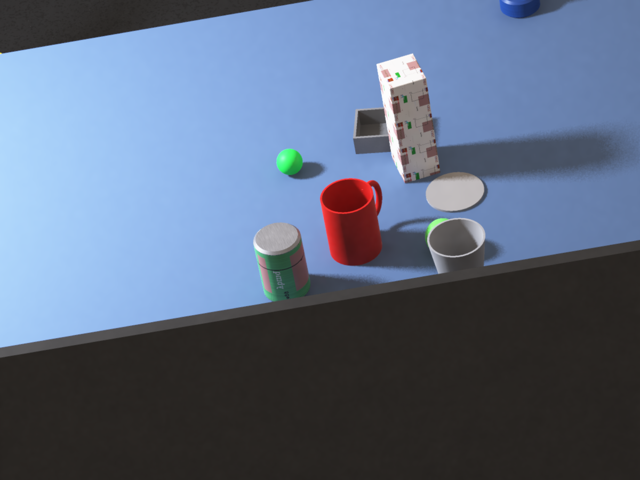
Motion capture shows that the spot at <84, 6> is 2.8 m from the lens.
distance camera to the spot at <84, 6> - 2.8 m.
